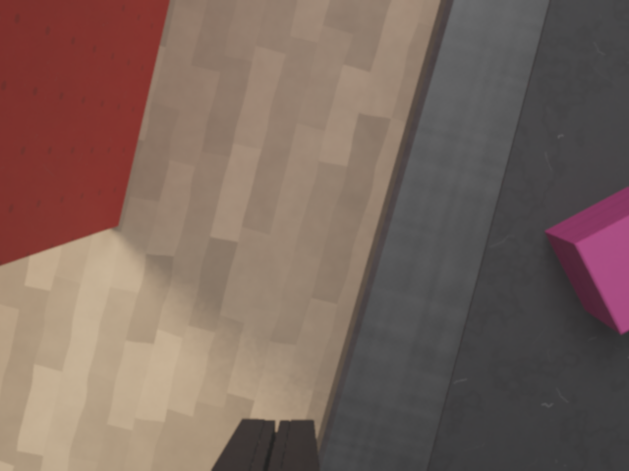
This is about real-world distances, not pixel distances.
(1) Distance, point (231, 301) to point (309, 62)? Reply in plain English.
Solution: The segment joining point (231, 301) and point (309, 62) has a length of 34 cm.
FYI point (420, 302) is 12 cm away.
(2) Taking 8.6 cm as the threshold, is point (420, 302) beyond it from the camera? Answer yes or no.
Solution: Yes
